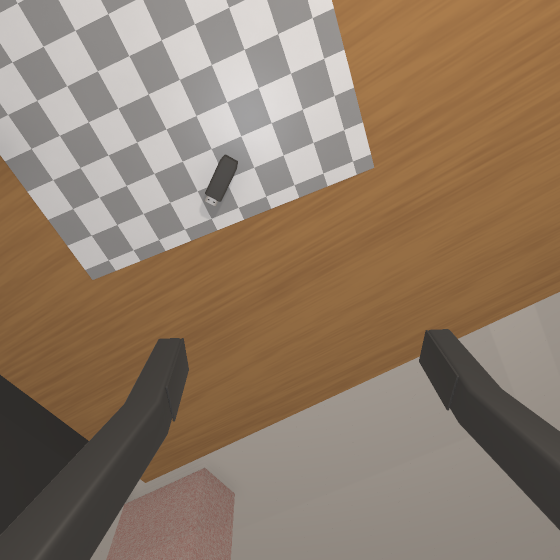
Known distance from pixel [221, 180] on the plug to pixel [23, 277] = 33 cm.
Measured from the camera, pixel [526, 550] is 265 cm away.
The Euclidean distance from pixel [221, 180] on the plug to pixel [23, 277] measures 33 cm.
